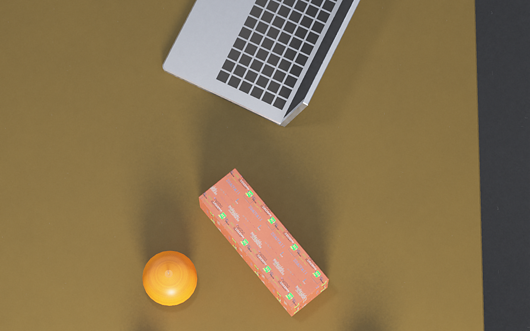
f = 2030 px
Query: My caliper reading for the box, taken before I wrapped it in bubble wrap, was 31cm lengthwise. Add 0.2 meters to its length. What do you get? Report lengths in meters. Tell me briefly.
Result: That comes to 0.51 meters.
